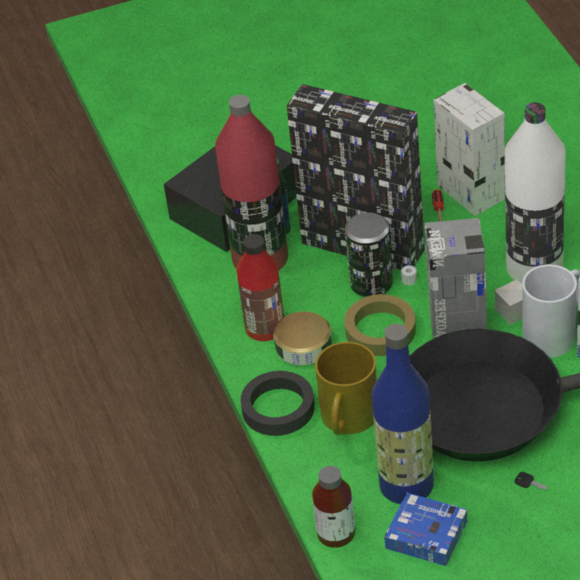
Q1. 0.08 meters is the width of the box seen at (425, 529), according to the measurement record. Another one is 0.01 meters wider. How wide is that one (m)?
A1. 0.09 meters.

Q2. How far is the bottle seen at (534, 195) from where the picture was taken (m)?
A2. Approximately 2.45 meters.

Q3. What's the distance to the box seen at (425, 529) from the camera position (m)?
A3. Approximately 2.24 meters.

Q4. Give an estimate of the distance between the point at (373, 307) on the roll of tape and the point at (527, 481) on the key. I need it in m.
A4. Approximately 0.34 meters.

